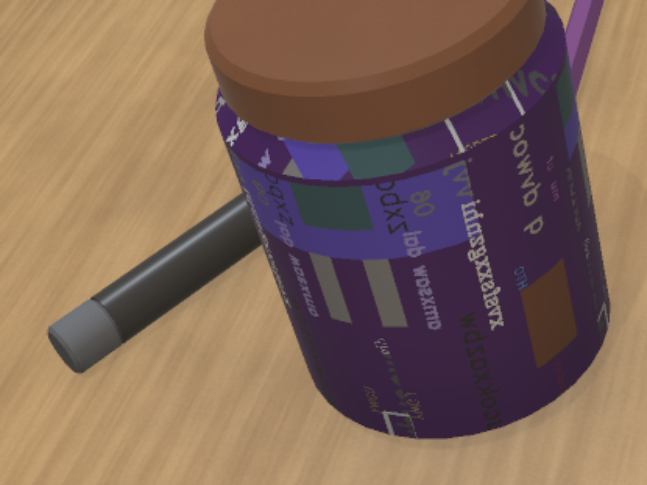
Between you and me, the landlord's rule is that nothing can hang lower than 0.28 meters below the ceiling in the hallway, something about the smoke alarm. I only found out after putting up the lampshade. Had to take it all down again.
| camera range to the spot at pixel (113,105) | 0.476 meters. |
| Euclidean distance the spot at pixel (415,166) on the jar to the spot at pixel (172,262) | 0.126 meters. |
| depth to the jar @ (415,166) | 0.271 meters. |
